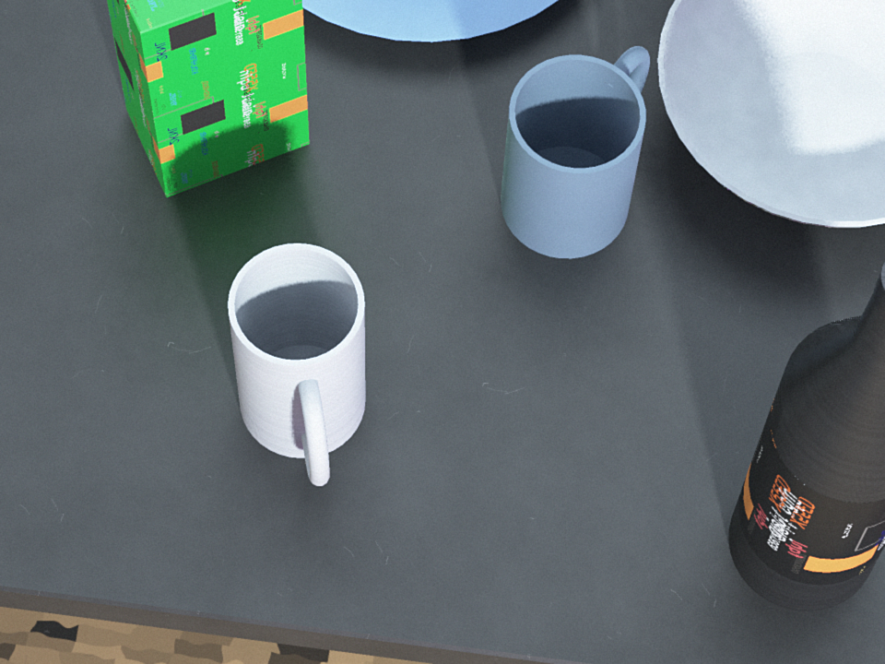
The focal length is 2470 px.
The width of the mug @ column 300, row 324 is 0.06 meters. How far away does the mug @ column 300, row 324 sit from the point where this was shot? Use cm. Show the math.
Real span ≈ 6.0 cm (as stated)
Edge pixels: (235, 364), (364, 364)
Apparent span = 364 - 235 = 129 px
Depth = focal length * real span / apparent span = 2470 * 6.0 / 129 = 114.9 cm
